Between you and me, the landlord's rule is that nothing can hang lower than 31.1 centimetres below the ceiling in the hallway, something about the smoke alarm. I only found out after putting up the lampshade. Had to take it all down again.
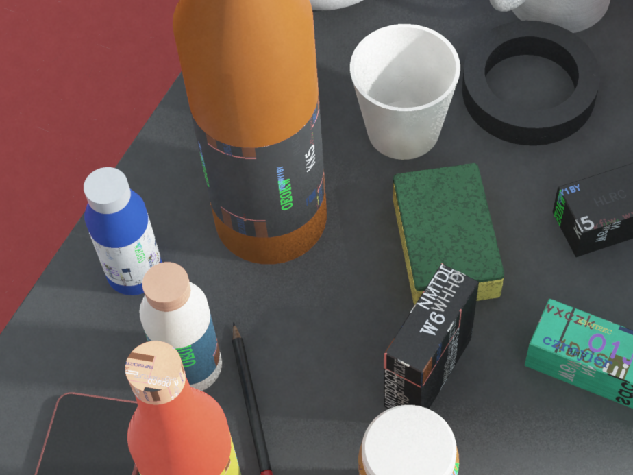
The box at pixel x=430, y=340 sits 84.4 centimetres from the camera.
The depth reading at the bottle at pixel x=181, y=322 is 84.7 centimetres.
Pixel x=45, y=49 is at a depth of 194.1 centimetres.
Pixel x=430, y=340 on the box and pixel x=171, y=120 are 33.2 centimetres apart.
